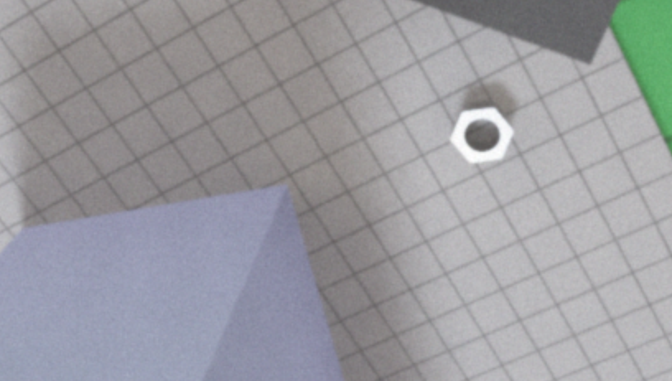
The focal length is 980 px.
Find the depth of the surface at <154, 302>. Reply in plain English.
That's 15.9 cm.

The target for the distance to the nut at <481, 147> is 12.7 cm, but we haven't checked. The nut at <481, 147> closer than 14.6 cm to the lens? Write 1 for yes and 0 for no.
0

